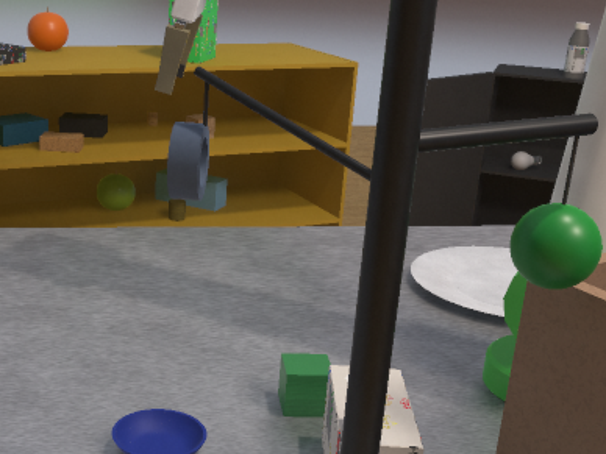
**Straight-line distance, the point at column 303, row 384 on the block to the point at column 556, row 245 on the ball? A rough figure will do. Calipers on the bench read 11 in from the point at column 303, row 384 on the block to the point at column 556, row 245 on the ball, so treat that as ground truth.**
11 in

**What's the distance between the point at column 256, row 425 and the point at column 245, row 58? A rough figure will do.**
about 36 in

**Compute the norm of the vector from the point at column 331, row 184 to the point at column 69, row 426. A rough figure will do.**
about 39 in

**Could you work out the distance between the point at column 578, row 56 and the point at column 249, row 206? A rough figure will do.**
about 29 in

